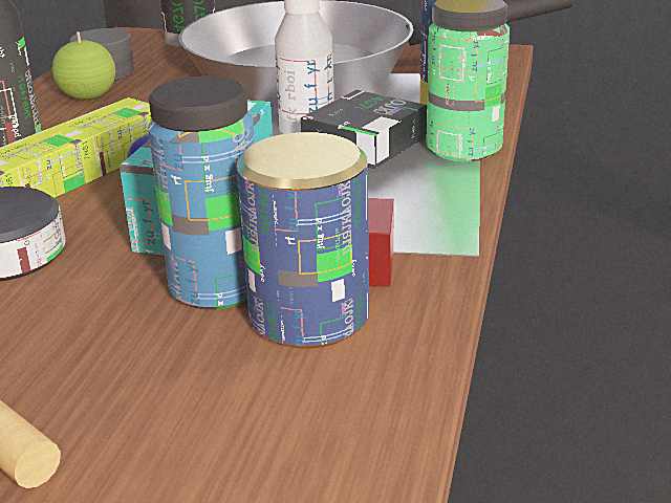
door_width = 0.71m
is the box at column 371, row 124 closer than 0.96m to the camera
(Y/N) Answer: Y
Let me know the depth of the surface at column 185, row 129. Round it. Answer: 0.54m
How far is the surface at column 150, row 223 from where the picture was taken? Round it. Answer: 0.65m
